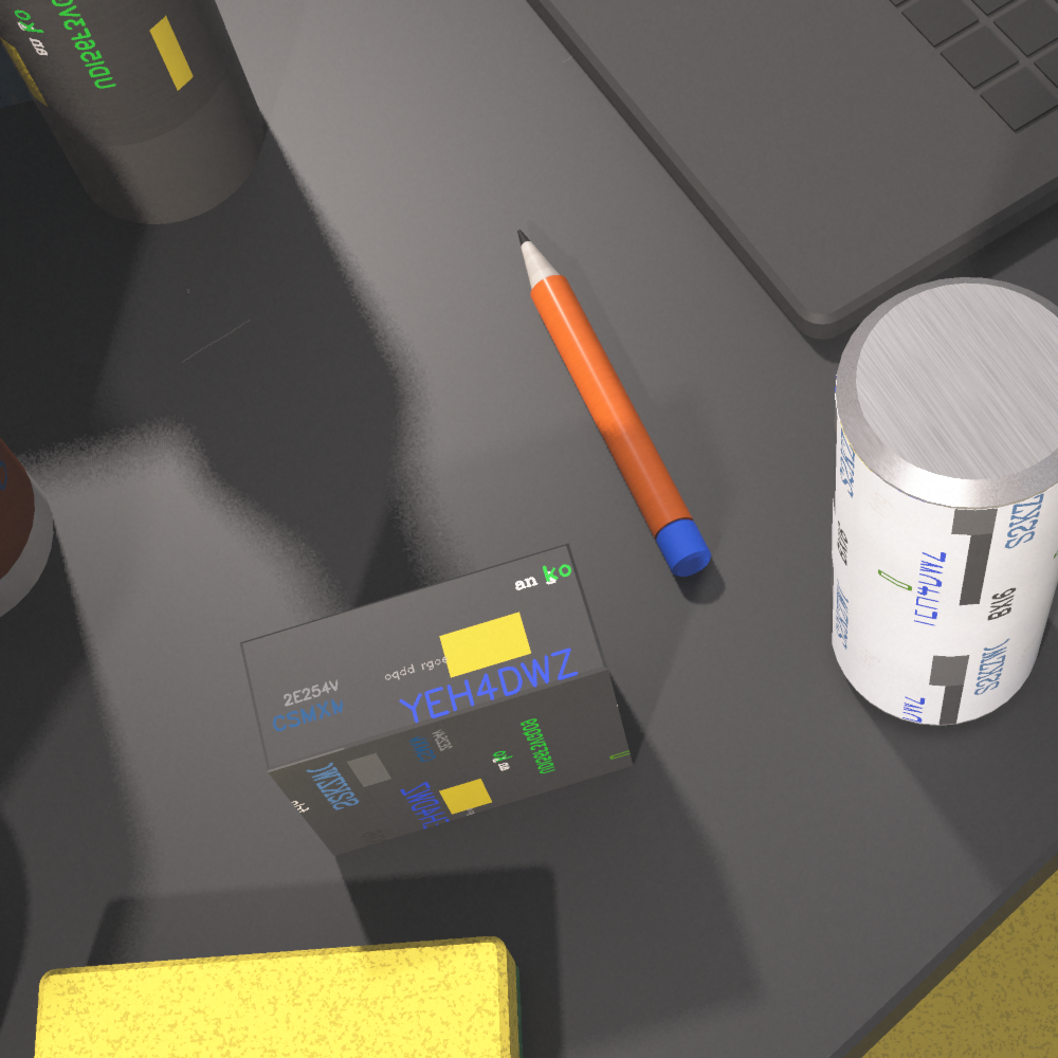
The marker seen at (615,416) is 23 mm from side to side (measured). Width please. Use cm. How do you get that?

True size = 2.3 cm (given)
So the width is 2.3 cm.
